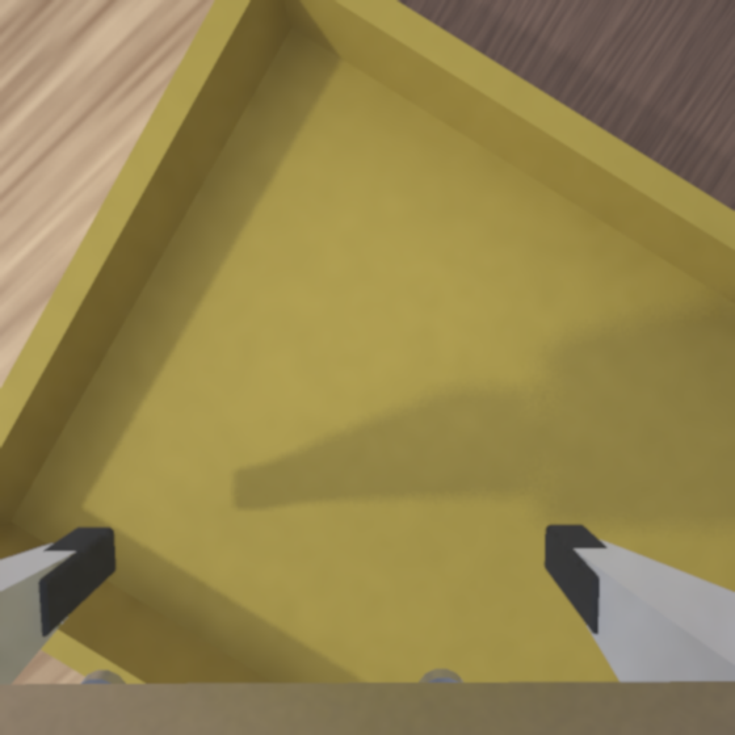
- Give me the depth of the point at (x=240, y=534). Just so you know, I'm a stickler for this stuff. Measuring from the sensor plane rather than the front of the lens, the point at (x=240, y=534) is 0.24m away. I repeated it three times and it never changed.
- 0.24m
